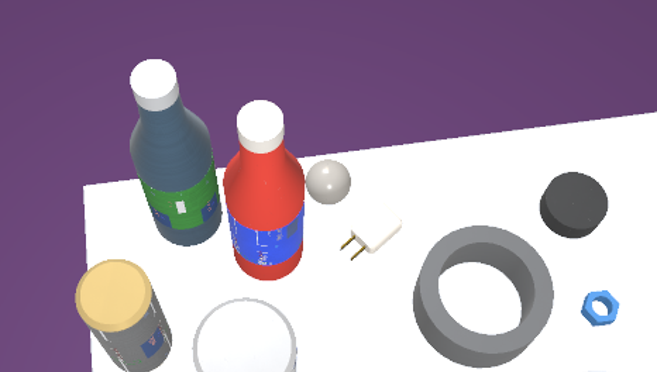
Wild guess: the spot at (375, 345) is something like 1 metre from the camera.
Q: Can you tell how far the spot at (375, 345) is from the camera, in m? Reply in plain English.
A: 0.765 metres from the camera.
